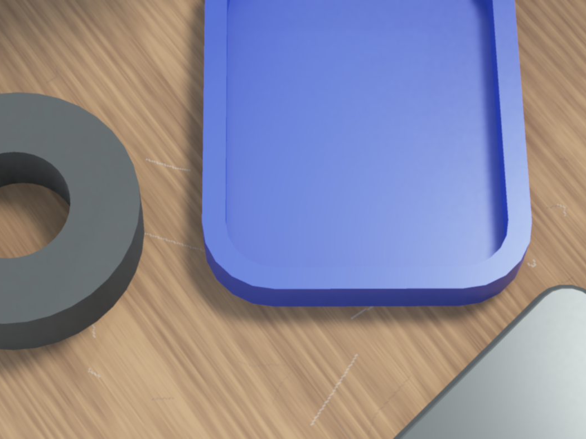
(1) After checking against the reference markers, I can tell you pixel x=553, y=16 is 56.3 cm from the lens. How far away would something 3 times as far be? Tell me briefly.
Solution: It works out to 168.9 cm.
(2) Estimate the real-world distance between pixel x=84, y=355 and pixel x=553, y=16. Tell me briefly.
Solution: In the real scene, pixel x=84, y=355 and pixel x=553, y=16 are separated by 18.9 cm, point to point.
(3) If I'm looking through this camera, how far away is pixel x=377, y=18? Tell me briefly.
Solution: The z-distance from the camera to pixel x=377, y=18 is 55.8 cm.
